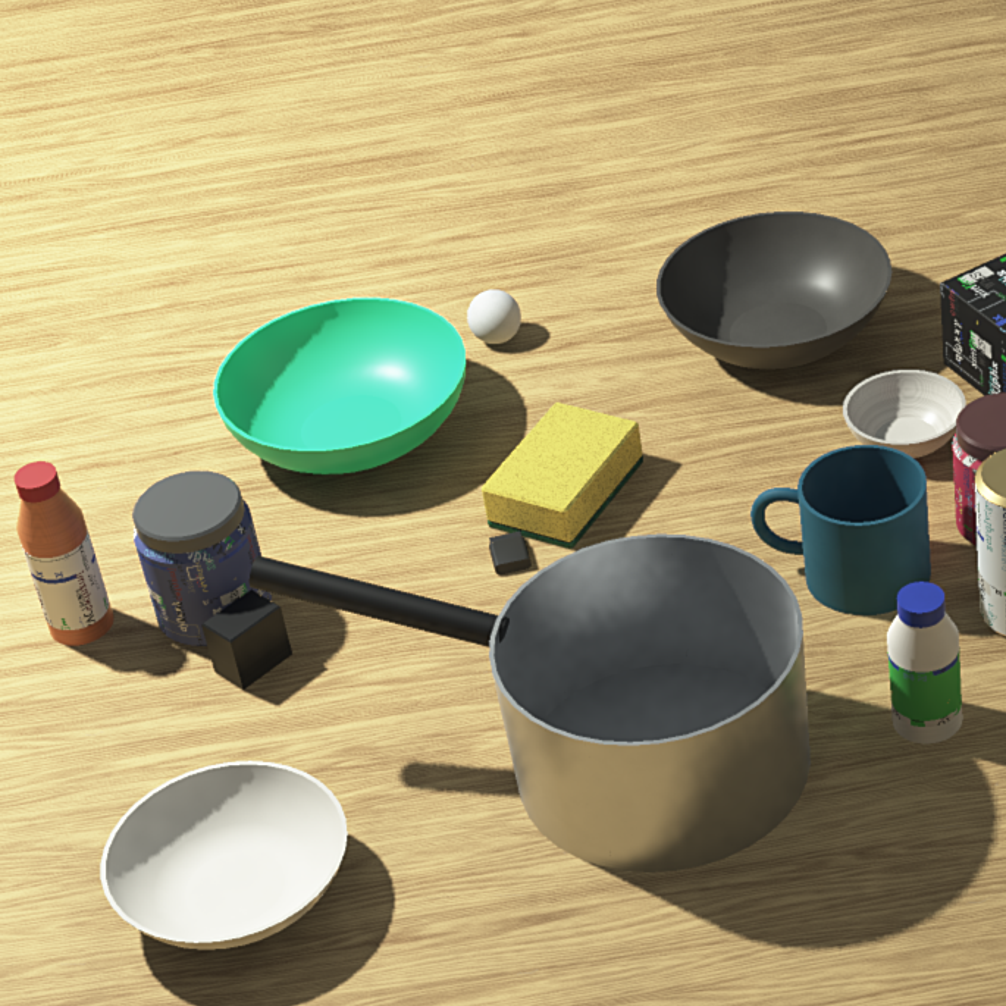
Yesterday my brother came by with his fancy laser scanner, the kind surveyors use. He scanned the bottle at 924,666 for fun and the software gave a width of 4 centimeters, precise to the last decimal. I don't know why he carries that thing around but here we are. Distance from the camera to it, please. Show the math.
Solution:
Actual span ≈ 4.0 cm, as given
Opposite edges: (888, 664), (959, 660)
Span in the image = √((959 − 888)² + (664 − 660)²) = 71 px
Focal length ≈ 2820 px
Distance = focal length × actual span ÷ span in the image = 2820 × 4.0 ÷ 71 = 158.9 cm
